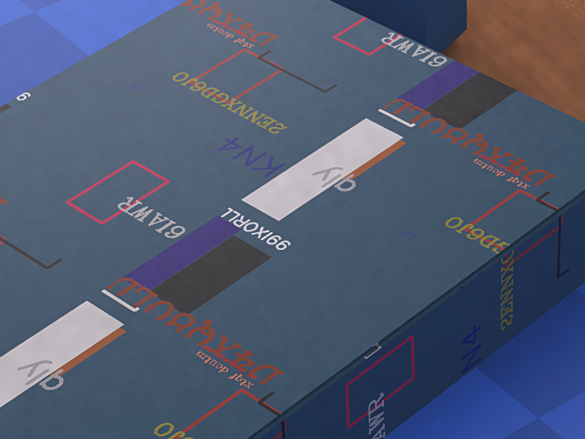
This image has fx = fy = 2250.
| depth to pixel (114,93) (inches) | 21.9 |
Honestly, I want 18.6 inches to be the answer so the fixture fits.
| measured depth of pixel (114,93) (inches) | 21.9 |
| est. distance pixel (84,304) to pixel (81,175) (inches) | 1.9 |
